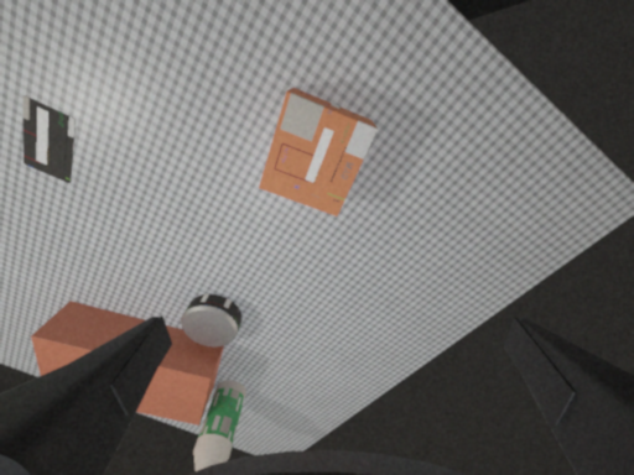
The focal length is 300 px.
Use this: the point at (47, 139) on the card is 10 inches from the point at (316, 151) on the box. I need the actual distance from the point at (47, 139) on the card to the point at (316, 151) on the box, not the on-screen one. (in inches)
10 inches.

